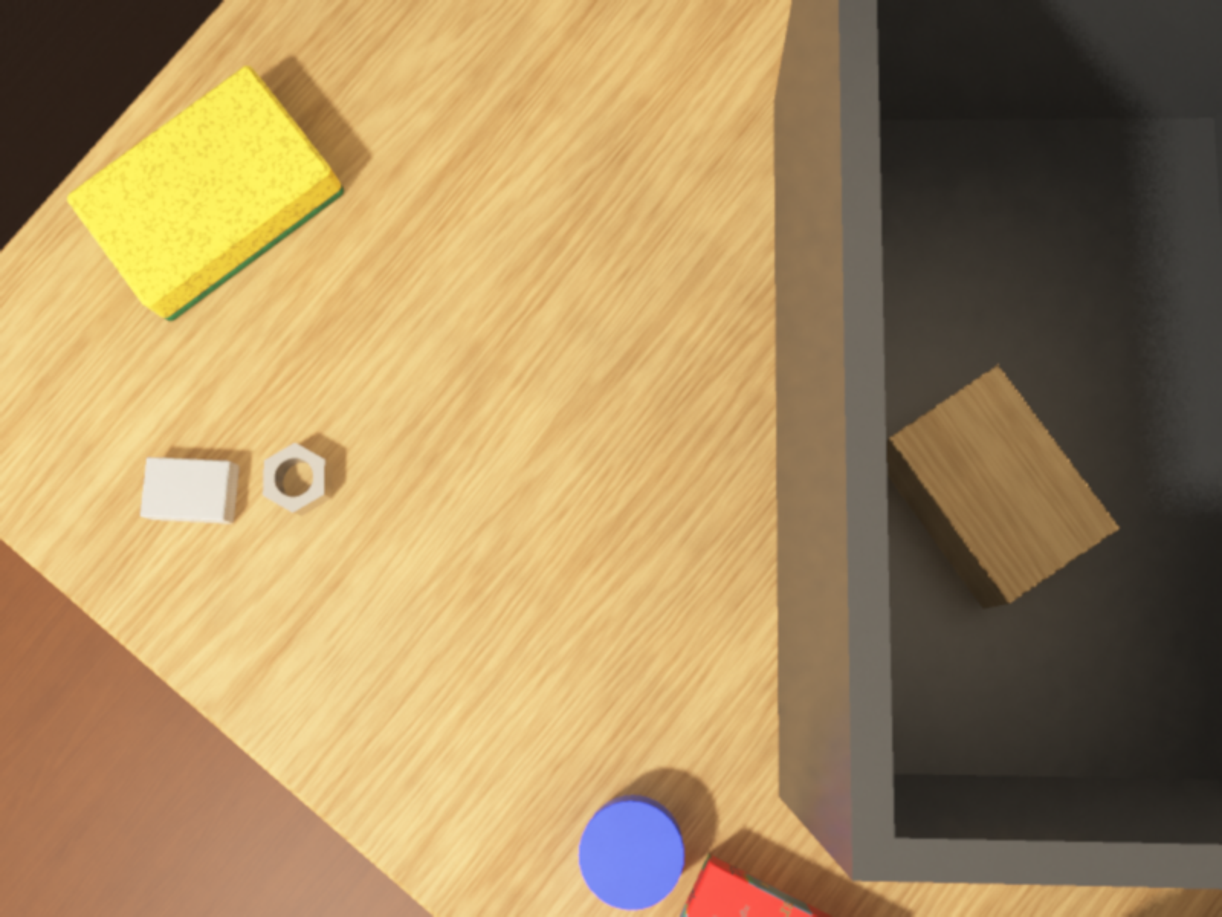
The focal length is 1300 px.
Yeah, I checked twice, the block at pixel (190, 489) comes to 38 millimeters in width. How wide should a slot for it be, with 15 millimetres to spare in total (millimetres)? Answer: 53 millimetres
